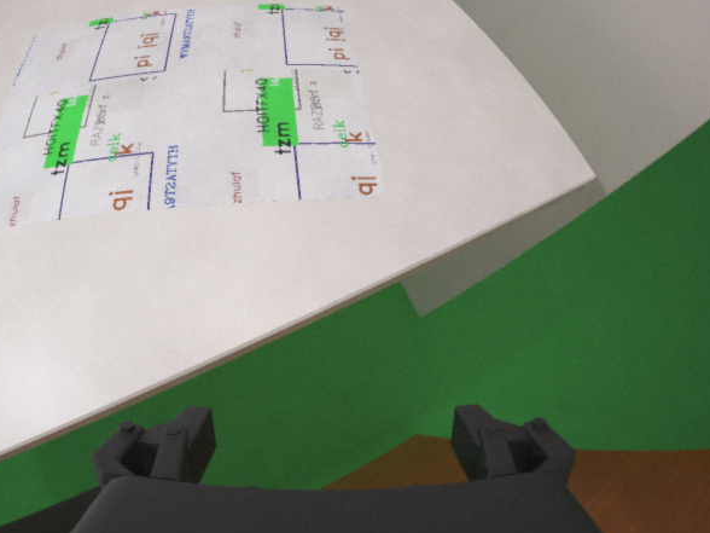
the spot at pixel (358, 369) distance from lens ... 114 cm
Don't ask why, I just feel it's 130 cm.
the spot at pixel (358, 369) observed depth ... 114 cm
